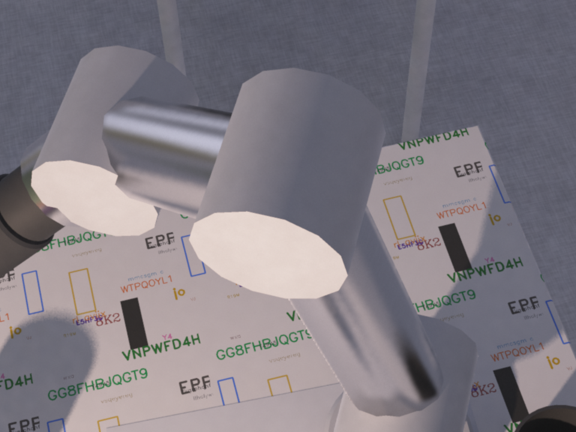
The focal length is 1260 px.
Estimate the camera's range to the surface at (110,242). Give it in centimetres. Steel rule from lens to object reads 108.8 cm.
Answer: 108.8 centimeters
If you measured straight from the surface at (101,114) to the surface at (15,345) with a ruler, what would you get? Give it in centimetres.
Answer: 31 centimeters
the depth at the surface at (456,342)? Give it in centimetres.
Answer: 88.3 centimeters
